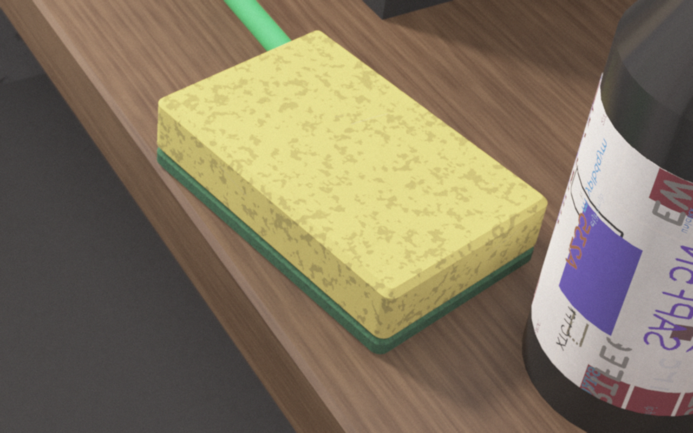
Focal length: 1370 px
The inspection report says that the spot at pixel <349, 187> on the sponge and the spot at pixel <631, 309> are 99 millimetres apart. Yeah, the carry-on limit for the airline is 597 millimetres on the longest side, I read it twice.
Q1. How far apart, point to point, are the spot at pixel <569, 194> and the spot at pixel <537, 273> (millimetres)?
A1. 72 millimetres

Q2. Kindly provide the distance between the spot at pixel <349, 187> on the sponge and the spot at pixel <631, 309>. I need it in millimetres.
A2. 99 millimetres

